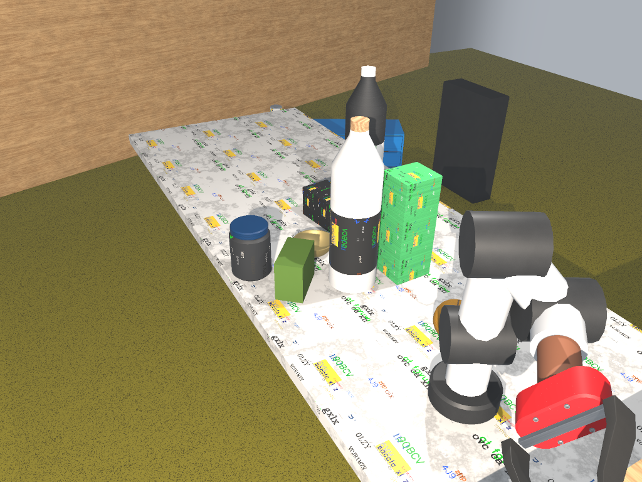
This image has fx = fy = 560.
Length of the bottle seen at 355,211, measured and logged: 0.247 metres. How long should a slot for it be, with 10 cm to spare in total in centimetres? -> 34.7 cm
